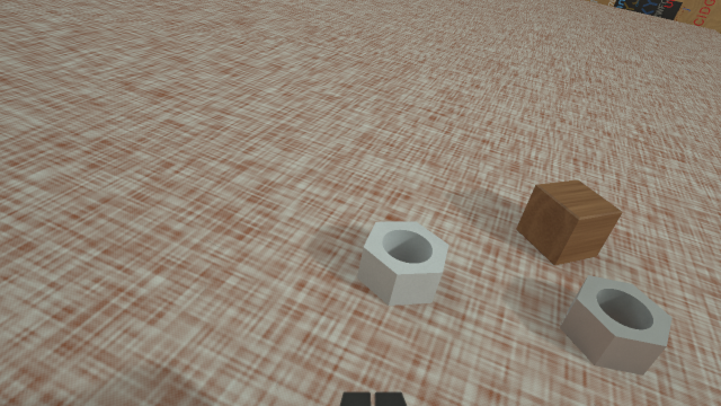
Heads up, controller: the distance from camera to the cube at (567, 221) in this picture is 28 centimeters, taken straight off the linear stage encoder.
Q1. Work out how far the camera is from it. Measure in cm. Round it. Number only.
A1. 28

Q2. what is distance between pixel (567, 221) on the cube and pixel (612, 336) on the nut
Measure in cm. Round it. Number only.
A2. 8

